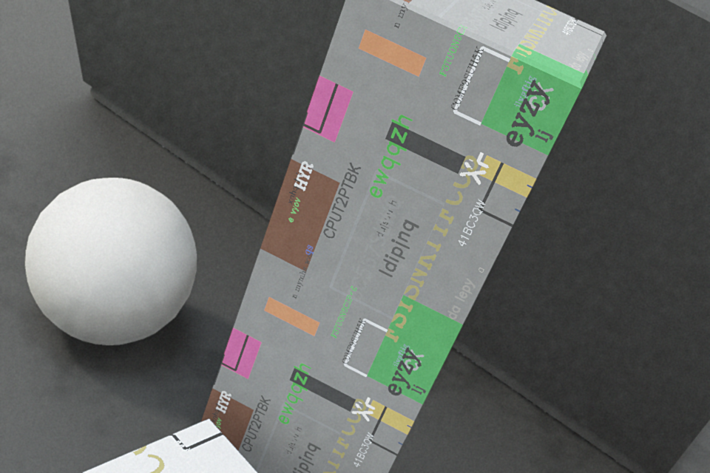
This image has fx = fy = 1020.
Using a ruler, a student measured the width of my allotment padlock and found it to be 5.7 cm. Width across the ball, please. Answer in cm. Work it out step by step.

Distance ≈ 33.7 cm
Edge pixels: (35, 299), (187, 223)
Span in pixels = sqrt((187 - 35)^2 + (299 - 223)^2) = 170 px
Real span = distance * span in pixels / focal length = 33.7 * 170 / 1020 = 5.6 cm
